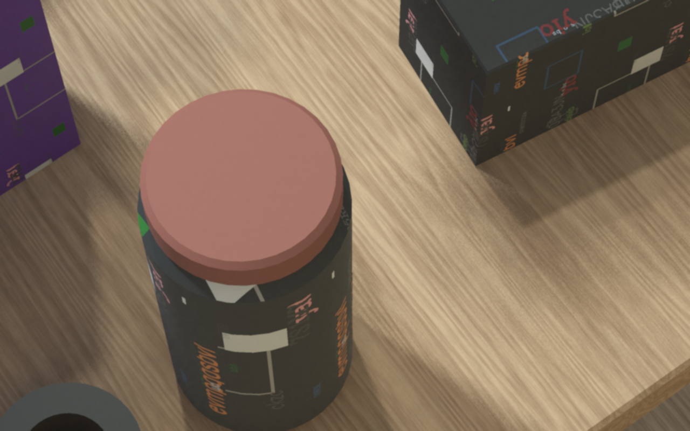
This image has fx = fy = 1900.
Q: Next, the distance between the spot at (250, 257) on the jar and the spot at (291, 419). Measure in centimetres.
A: ~13 centimetres
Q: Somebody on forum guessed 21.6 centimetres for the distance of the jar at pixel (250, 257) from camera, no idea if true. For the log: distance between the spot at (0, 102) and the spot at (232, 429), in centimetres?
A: ~14.1 centimetres
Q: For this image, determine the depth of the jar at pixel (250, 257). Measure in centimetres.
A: ~54.9 centimetres
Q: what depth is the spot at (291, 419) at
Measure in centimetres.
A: ~66.4 centimetres
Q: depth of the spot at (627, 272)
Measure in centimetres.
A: ~70.5 centimetres
